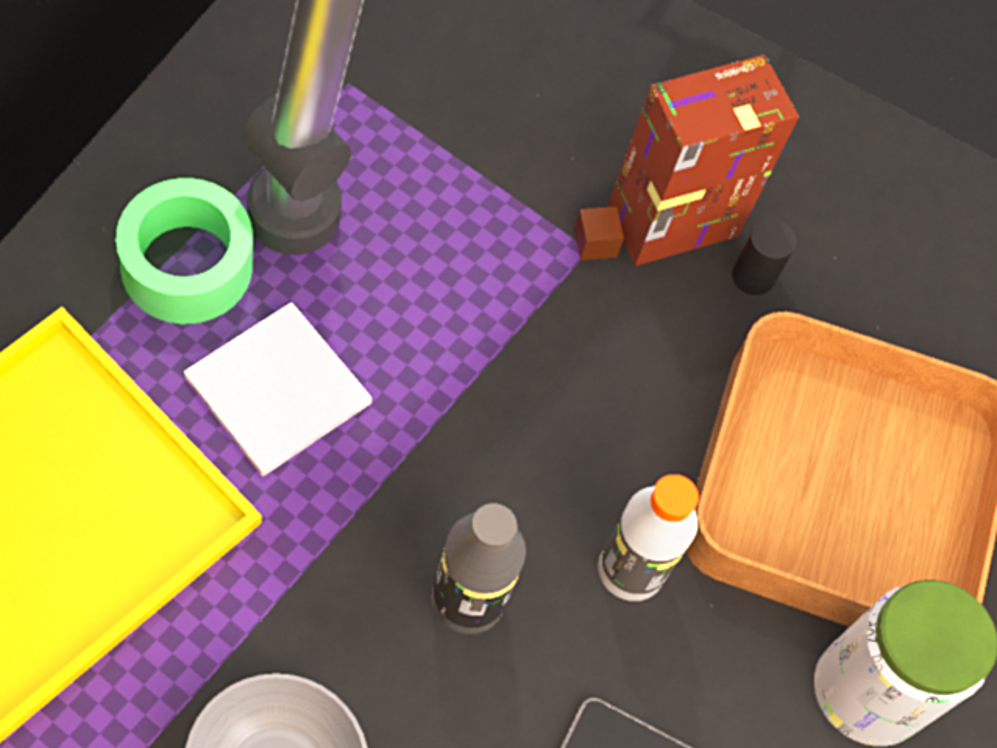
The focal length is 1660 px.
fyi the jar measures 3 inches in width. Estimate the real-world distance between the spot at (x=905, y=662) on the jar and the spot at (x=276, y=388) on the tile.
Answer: 19 inches.
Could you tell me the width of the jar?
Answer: 3 inches.
